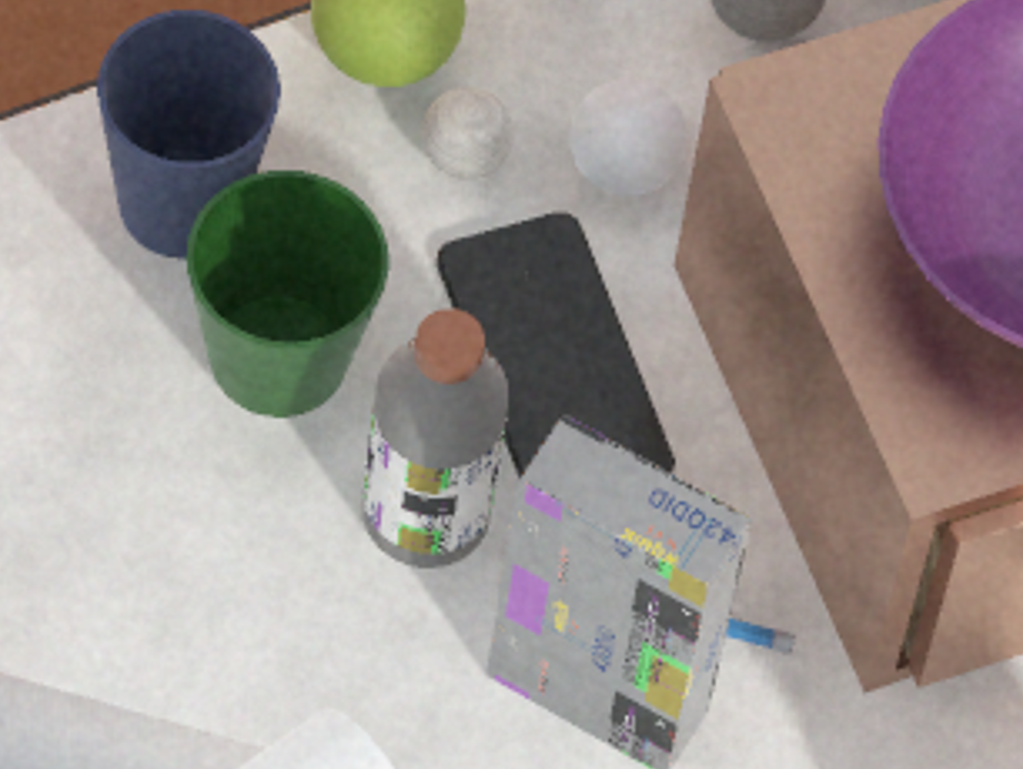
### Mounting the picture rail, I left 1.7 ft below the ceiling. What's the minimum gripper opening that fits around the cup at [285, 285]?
0.3 ft.

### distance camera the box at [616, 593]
9.9 ft.

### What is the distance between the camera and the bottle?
10.1 ft.

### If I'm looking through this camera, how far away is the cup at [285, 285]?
10.6 ft.

